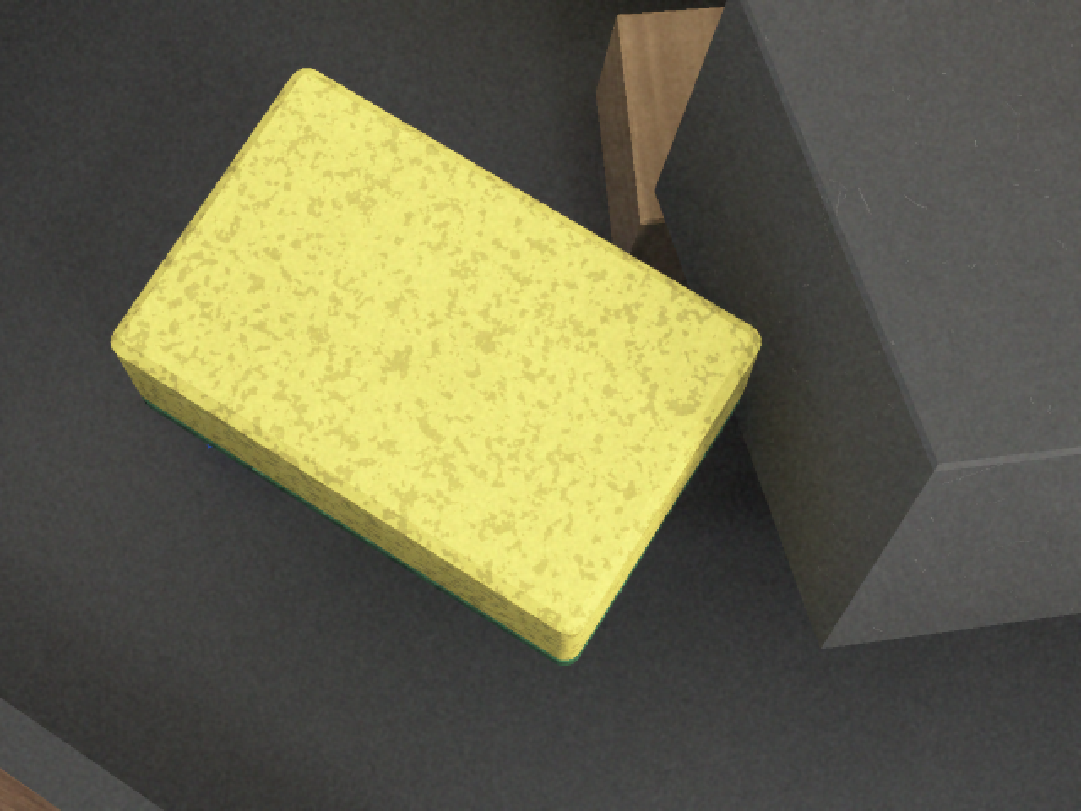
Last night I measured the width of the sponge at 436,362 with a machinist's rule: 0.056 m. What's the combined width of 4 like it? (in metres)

0.224

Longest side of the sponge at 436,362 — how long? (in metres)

0.079

